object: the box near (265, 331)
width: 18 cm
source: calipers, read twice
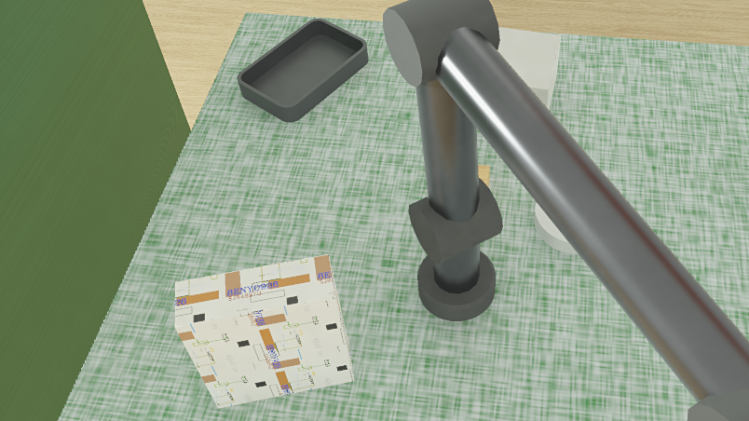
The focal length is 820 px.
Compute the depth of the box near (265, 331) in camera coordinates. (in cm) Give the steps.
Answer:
True size = 18.0 cm (your figure)
Opposite edges: (186, 347), (342, 316)
Apparent size = √((342 - 186)² + (347 - 316)²) = 159 px
Distance from the camera = focal length × true size / apparent size = 820 × 18.0 / 159 = 92.8 cm
